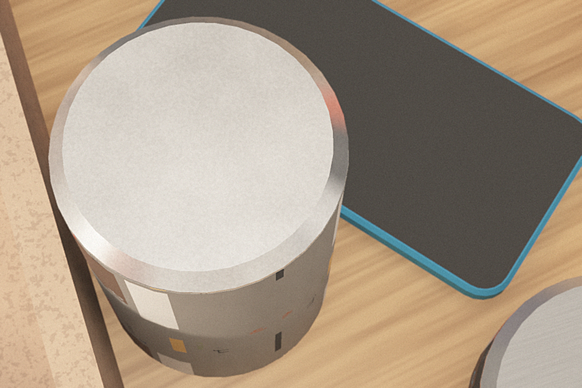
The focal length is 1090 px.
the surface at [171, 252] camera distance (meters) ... 0.26
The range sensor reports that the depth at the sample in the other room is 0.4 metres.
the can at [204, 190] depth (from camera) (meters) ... 0.26
